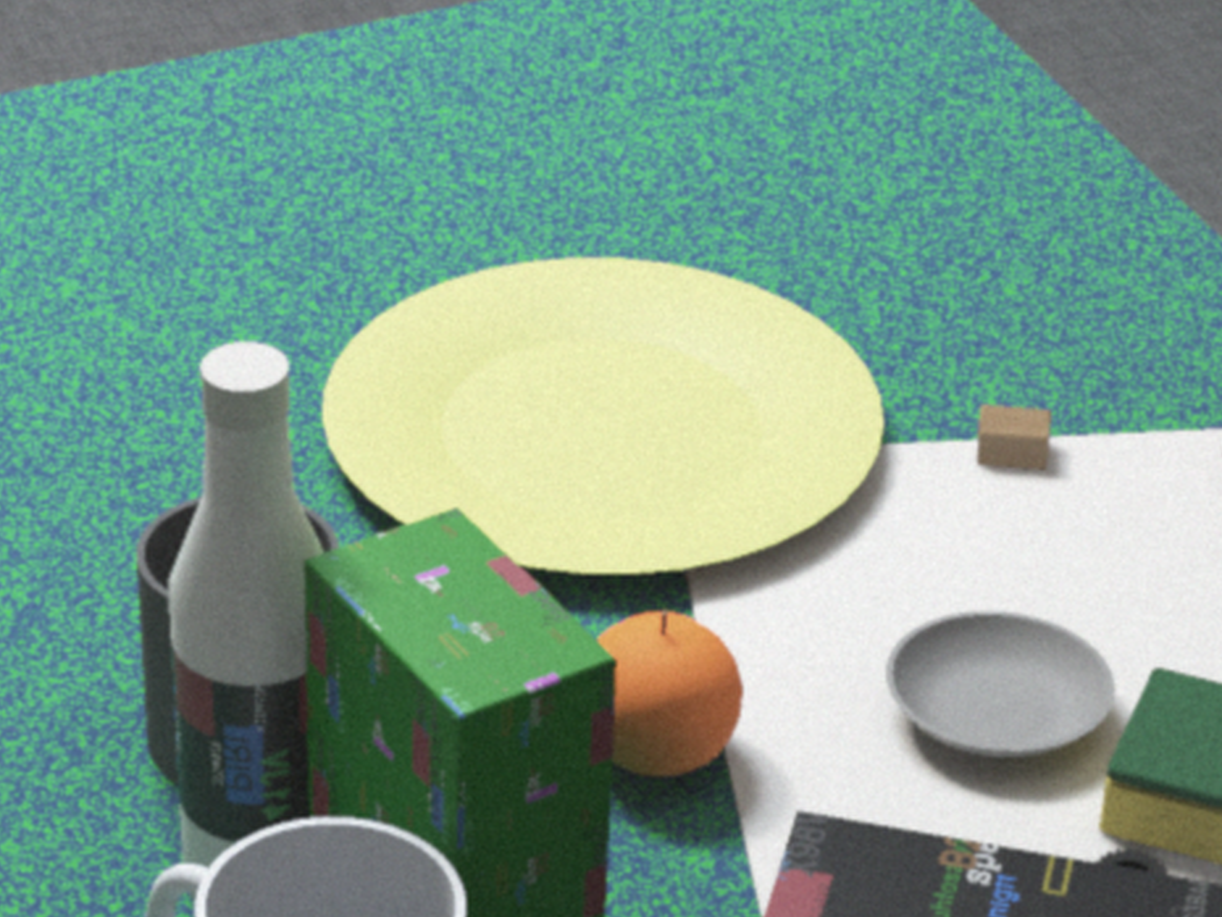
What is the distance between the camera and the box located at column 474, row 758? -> ~128cm
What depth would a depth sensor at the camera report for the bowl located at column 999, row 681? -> ~154cm
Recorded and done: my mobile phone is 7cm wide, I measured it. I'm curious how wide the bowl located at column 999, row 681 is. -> ~9cm
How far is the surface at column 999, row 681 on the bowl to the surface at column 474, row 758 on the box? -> ~34cm
